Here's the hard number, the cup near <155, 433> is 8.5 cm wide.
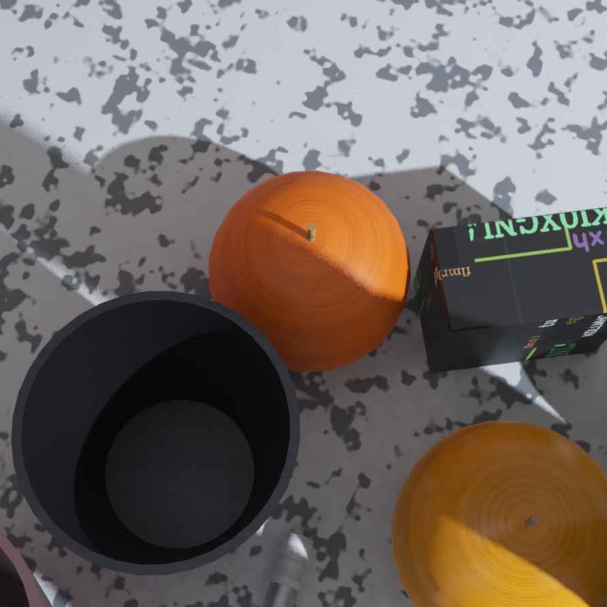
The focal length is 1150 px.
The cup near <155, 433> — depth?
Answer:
About 42 cm
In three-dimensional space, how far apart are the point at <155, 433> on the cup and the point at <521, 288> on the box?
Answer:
About 14.2 cm
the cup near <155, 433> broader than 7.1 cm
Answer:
Yes
